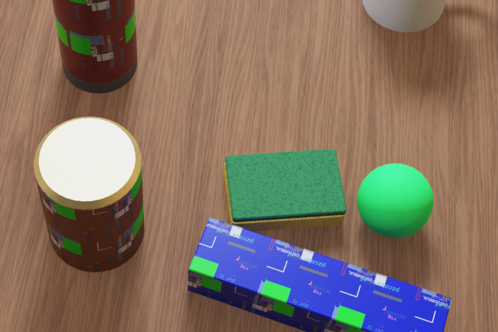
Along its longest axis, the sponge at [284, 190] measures 0.089 meters.
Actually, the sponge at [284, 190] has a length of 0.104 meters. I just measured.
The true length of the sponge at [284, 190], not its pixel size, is 0.104 meters.
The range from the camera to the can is 0.787 meters.
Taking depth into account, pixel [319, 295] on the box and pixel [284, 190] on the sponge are 0.112 meters apart.
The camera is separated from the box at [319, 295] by 0.835 meters.
